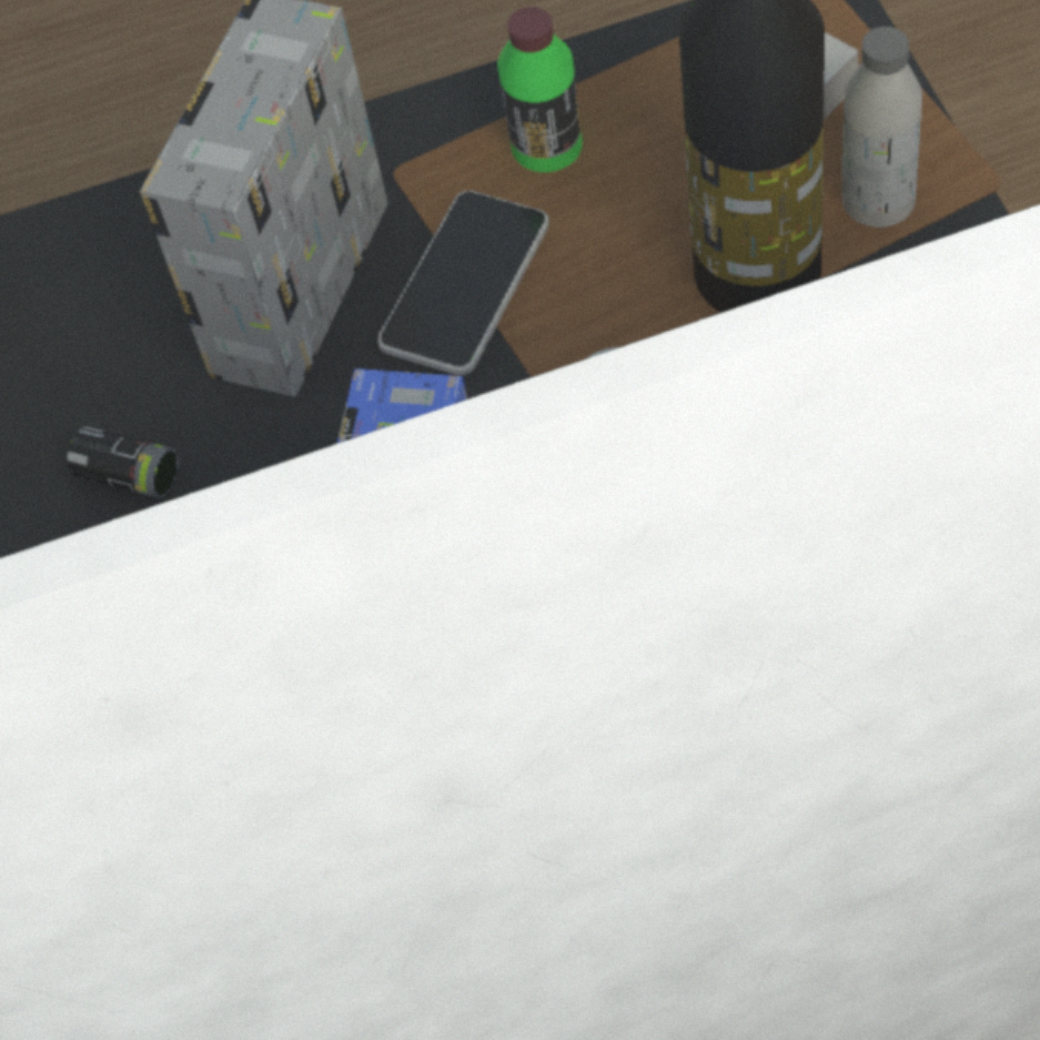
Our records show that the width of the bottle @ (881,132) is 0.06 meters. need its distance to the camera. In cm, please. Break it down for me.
Actual size ≈ 6.0 cm (given)
Edges: (843, 125), (918, 127)
Size in pixels = sqrt((918 - 843)^2 + (127 - 125)^2) = 75 px
Focal length ≈ 2290 px
Depth = focal length * actual size / size in pixels = 2290 * 6.0 / 75 = 183.2 cm
